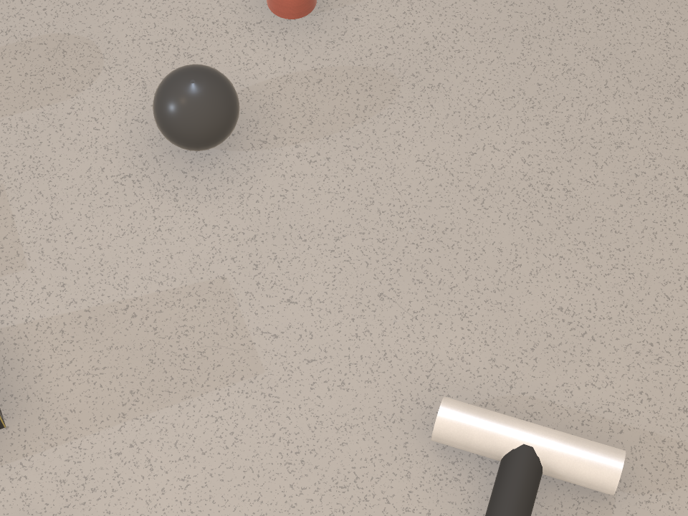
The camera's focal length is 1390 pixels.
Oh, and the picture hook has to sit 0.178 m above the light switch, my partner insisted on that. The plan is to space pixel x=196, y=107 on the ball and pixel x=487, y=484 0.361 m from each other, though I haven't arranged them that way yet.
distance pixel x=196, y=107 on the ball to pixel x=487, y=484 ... 0.298 m.
